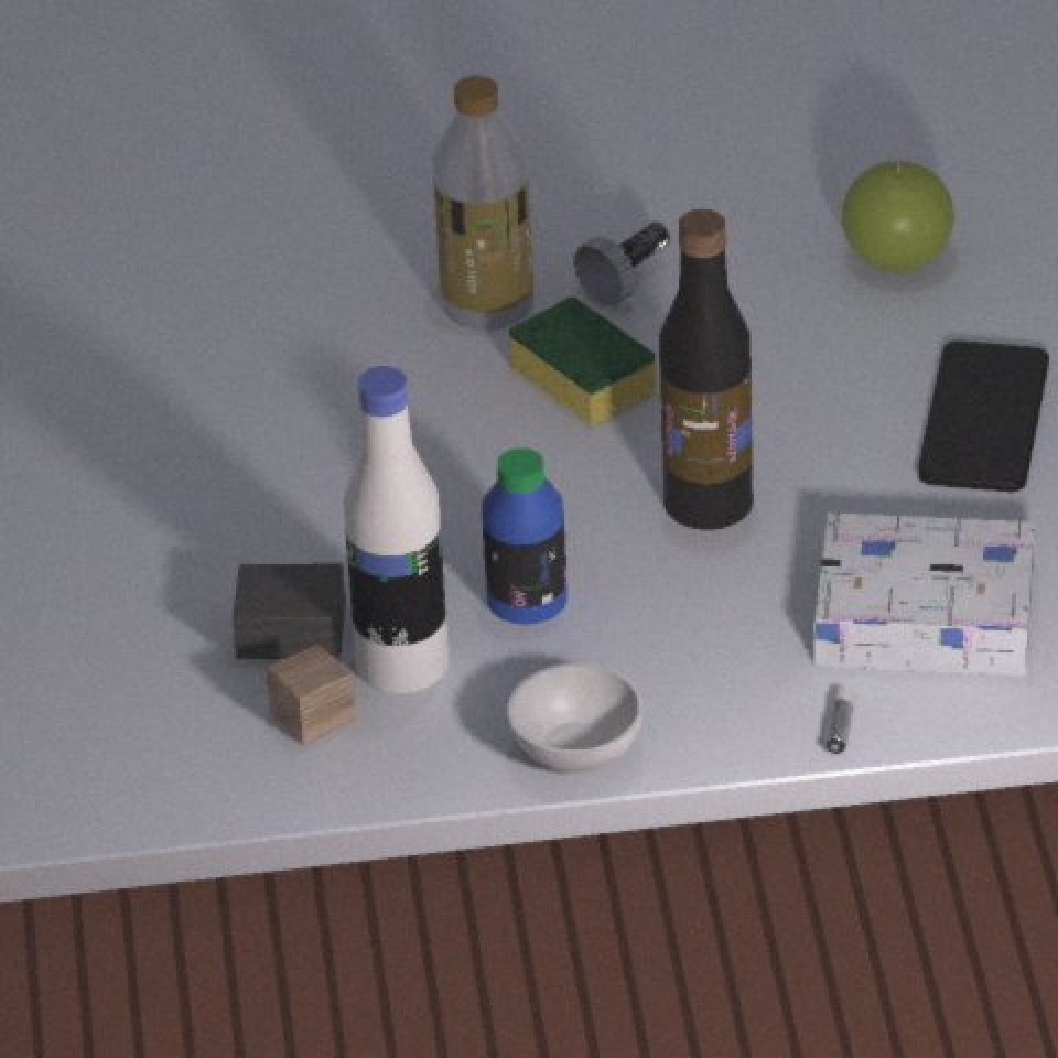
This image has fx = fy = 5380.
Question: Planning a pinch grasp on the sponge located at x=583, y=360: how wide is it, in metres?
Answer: about 0.07 m

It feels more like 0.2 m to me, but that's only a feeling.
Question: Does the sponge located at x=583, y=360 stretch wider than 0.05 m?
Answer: yes

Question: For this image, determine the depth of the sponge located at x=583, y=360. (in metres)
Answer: about 3.66 m

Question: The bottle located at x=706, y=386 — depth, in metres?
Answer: about 3.49 m

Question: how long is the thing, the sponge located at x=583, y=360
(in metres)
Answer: about 0.1 m

